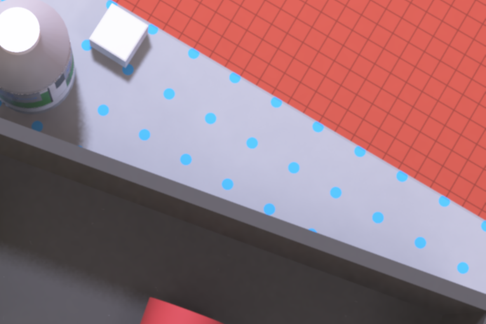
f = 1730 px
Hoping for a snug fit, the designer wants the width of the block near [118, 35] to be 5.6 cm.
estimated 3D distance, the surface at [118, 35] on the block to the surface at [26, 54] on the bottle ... 14.5 cm
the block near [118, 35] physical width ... 3.5 cm
